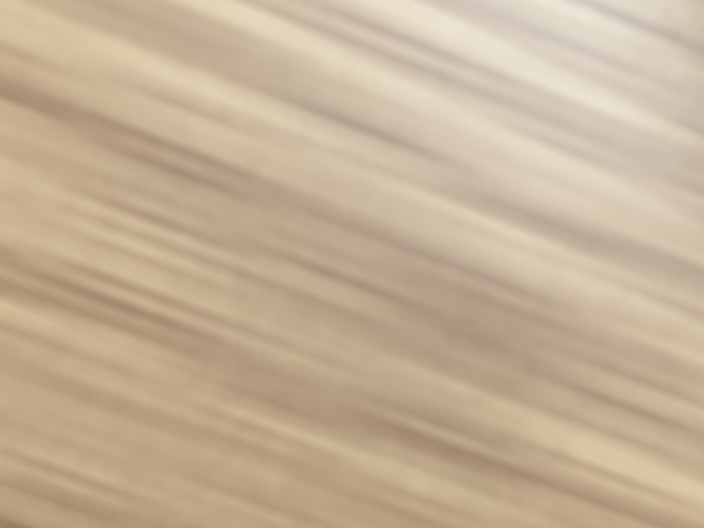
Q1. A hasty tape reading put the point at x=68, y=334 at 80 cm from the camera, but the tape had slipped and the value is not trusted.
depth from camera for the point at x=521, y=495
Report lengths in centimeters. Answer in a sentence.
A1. It's about 14.1 cm away.

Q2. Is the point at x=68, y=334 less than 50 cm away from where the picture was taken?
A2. yes

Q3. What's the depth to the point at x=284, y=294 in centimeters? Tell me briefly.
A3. Roughly 14.2 cm.

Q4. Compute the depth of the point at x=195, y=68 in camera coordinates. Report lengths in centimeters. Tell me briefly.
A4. Approximately 14.1 cm.

